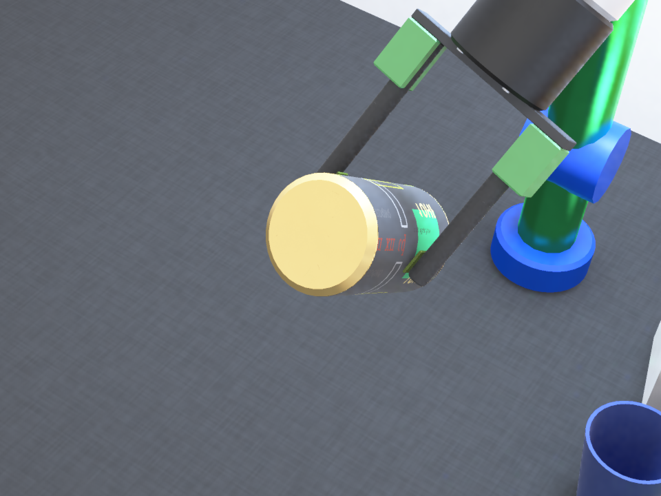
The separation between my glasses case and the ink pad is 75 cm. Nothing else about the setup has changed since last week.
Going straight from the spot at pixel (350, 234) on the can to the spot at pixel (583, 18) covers 16.4 cm.
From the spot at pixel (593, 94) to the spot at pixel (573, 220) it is 14.7 cm.
